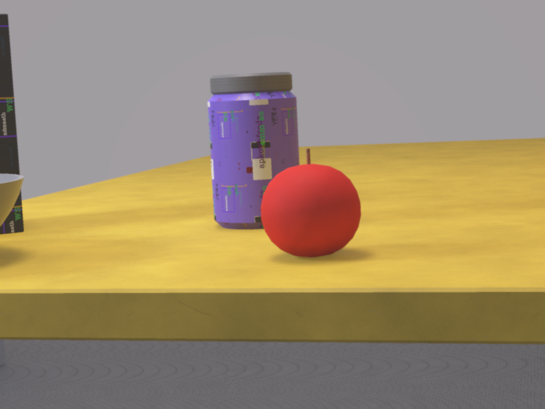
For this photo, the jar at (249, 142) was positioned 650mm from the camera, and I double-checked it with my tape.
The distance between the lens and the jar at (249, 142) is 650mm.
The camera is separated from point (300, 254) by 531mm.
